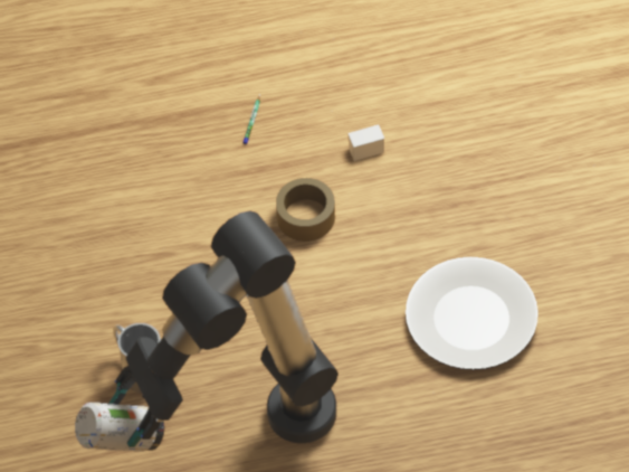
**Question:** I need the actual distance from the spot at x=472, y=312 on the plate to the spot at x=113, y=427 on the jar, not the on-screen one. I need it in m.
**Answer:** about 0.77 m

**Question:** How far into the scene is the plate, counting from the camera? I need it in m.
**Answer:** about 4.29 m

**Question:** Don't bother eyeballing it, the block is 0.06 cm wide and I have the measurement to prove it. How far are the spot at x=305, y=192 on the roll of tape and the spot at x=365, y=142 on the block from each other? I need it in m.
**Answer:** about 0.14 m

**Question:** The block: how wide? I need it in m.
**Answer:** 0.06 cm can't be right. It looks like about 0.06 m.

